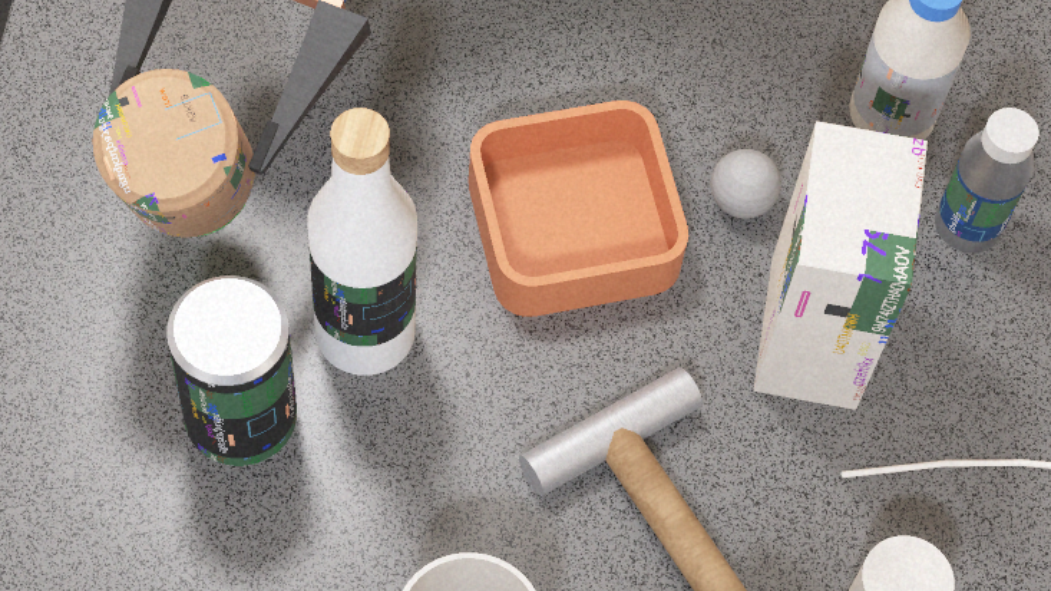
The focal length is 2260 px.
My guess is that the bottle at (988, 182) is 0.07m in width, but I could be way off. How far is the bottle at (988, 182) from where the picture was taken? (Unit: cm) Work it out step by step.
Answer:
Real size ≈ 4.2 cm
Endpoints: (956, 163), (1022, 196)
Size in the image = √((1022 − 956)² + (196 − 163)²) = 74 px
Depth = focal length × real size ÷ size in the image = 2260 × 4.2 ÷ 74 = 128.3 cm
